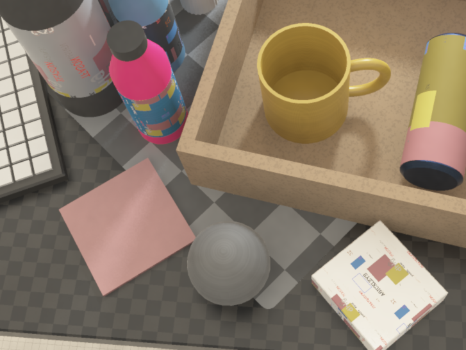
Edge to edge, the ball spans 6.6 cm.
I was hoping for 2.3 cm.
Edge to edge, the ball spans 6.6 cm.
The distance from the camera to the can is 61 cm.
